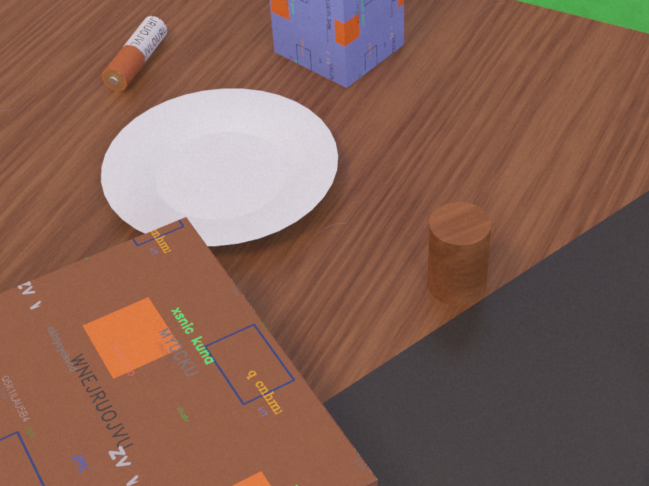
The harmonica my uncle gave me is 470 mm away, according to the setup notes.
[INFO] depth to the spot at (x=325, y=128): 764 mm
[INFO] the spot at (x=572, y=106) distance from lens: 791 mm
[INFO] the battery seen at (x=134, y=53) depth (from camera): 825 mm
